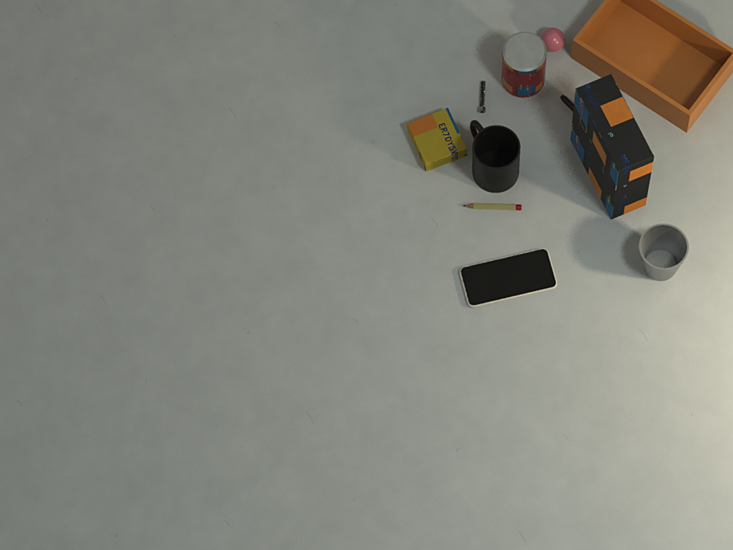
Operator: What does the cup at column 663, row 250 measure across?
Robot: 0.08 metres
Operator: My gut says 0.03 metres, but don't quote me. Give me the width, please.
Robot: 0.08 metres
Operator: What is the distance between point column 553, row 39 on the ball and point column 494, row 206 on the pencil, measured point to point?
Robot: 0.31 metres
